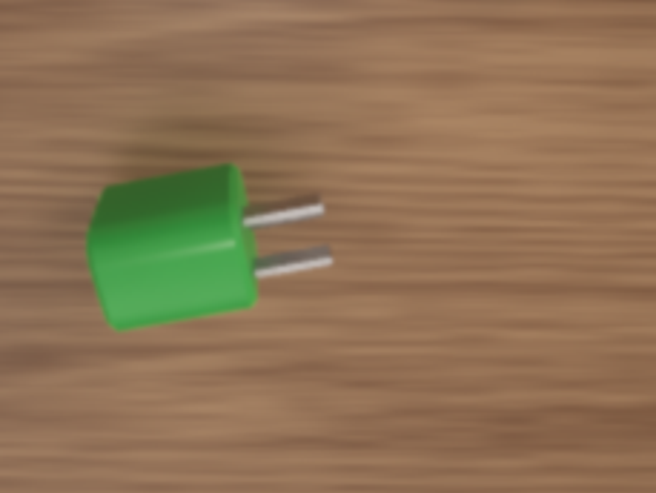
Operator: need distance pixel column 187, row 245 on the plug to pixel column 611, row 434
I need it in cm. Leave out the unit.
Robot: 13.9
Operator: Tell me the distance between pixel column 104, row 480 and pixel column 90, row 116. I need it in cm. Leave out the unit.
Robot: 10.6
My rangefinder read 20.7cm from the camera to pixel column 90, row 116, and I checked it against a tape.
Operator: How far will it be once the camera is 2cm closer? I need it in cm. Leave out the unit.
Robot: 18.7
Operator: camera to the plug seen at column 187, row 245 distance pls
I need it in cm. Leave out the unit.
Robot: 18.6
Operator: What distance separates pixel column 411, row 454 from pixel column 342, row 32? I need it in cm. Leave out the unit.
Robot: 11.9
